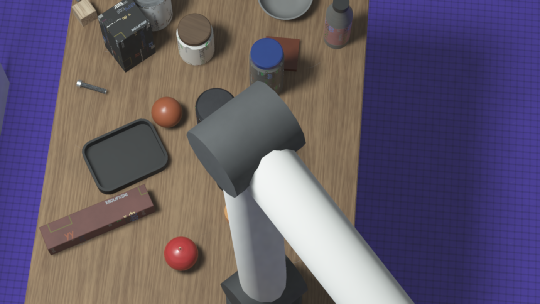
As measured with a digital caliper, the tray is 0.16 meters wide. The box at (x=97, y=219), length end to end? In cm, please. 23 cm.
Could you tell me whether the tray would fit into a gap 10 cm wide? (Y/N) N.
